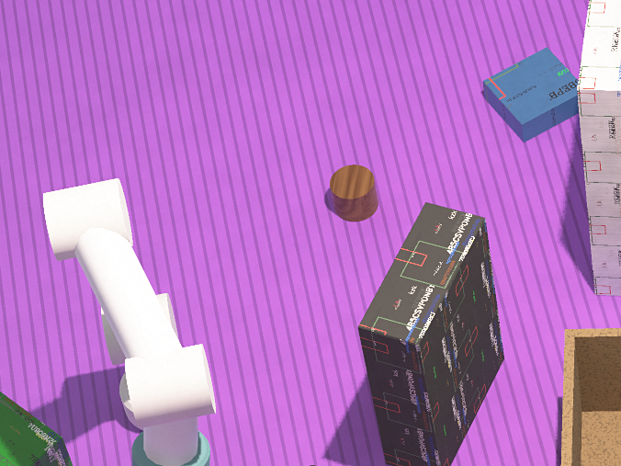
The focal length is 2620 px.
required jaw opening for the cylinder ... 0.04 meters
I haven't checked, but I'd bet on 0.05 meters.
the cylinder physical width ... 0.04 meters
